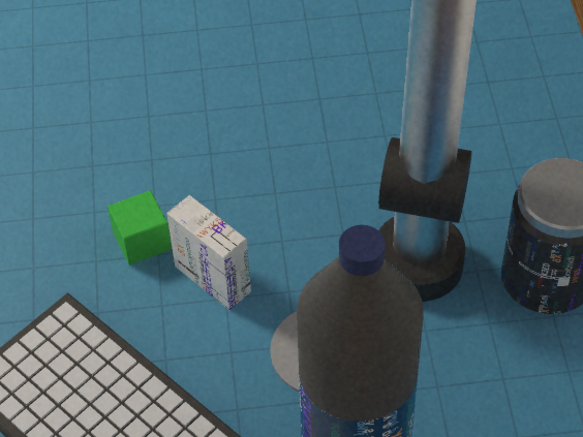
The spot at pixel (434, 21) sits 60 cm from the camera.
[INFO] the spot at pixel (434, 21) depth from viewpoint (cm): 60
